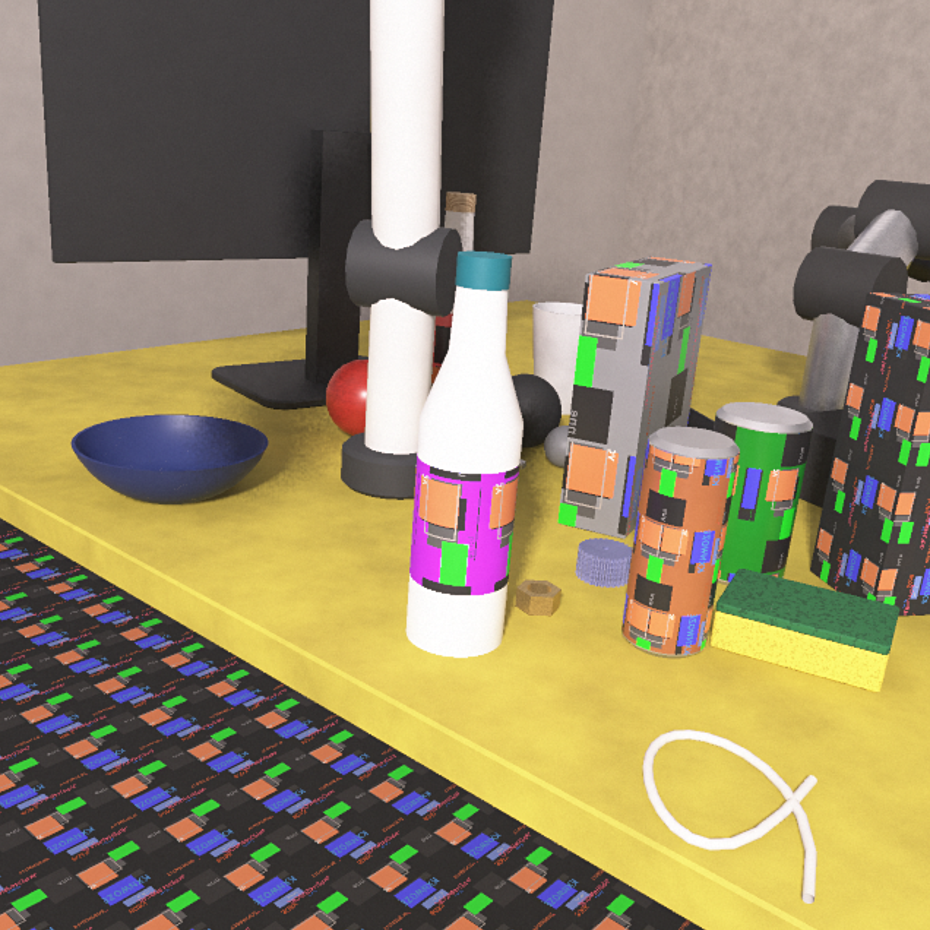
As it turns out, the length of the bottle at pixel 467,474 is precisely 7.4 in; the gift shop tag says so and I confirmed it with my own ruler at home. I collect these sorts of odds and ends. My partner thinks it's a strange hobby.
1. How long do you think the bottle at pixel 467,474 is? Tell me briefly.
7.4 in end to end.
